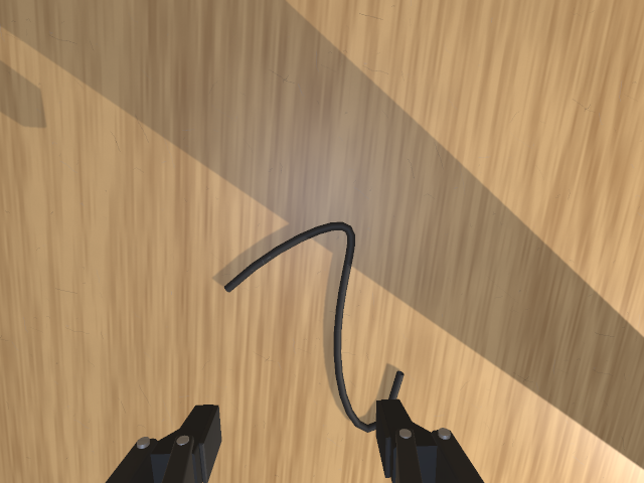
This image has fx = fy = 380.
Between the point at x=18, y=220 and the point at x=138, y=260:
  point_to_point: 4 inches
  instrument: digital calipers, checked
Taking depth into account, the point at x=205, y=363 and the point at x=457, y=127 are 12 inches apart.
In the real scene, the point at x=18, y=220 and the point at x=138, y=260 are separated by 4 inches, point to point.
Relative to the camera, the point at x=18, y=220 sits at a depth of 12 inches.
